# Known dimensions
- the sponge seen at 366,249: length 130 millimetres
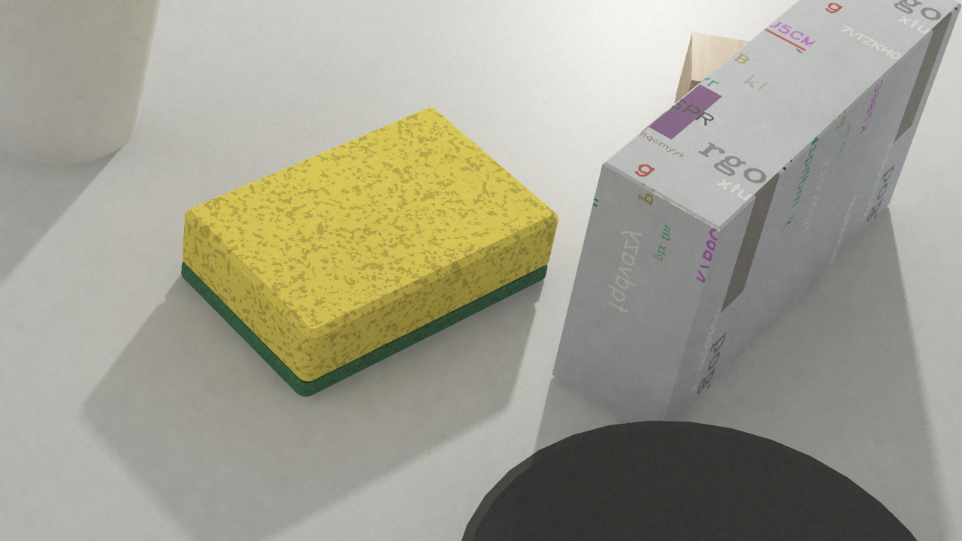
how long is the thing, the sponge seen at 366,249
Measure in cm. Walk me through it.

Real span = 13.0 cm, as given
So the length is 13.0 cm.
